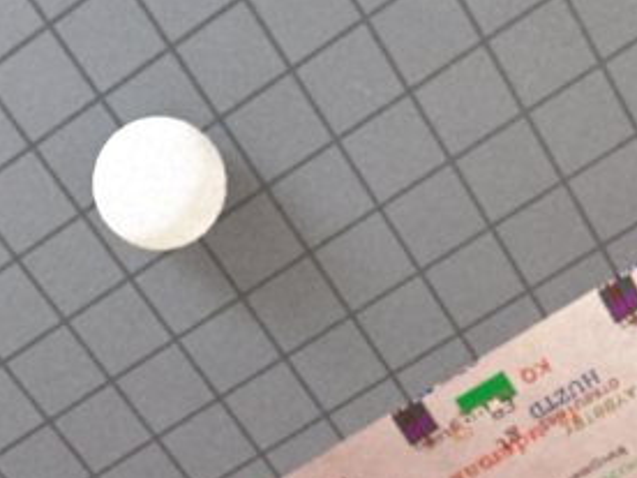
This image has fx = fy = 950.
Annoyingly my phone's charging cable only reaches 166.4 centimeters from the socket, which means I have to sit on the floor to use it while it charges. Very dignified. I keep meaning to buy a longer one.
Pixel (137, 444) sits 47.2 centimeters from the camera.
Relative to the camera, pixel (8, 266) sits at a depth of 43.6 centimeters.
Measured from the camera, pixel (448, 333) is 48.2 centimeters away.
